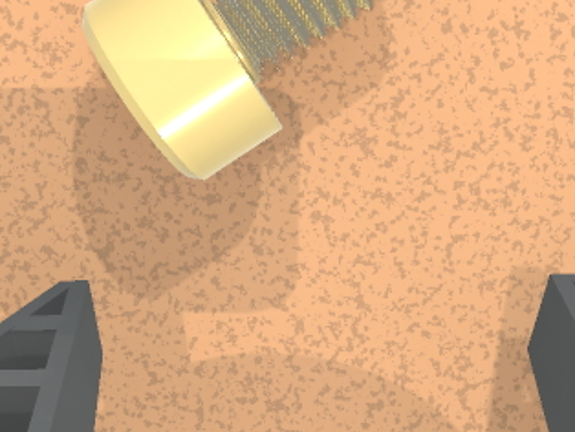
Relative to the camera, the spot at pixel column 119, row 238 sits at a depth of 6 inches.
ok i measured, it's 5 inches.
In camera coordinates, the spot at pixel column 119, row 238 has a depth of 5 inches.
